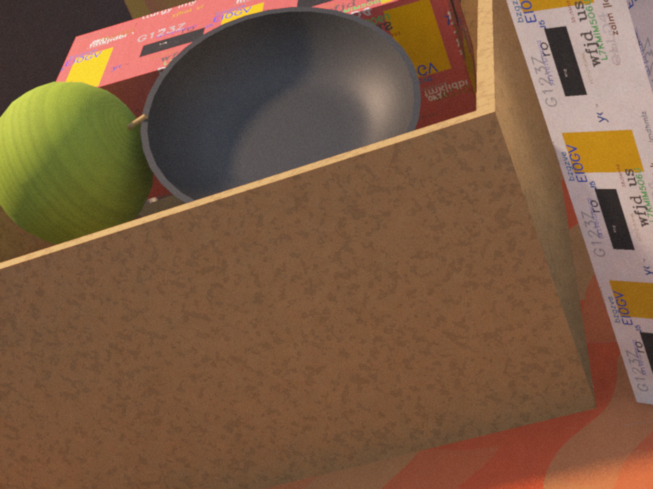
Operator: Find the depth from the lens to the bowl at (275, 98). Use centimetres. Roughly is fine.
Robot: 53 cm.
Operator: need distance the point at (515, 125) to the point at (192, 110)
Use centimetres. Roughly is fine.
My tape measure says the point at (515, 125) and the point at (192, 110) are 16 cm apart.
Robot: 16 cm.
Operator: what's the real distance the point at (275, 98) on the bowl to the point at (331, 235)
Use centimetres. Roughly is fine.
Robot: 15 cm.
